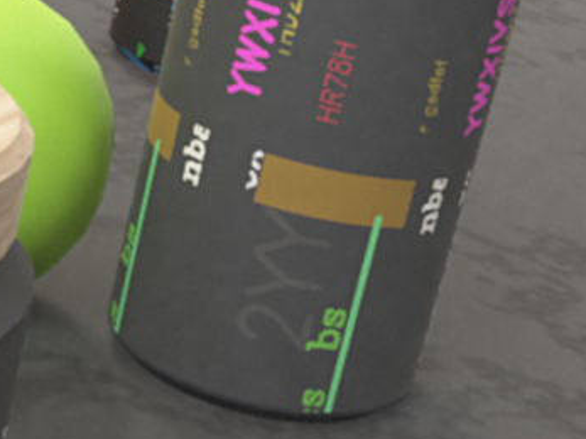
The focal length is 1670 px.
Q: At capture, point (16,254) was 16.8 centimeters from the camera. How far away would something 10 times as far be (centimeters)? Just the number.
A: 168
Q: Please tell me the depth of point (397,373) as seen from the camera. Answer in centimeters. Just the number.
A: 30.3
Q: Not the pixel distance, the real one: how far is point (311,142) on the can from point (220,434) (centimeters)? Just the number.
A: 5.3
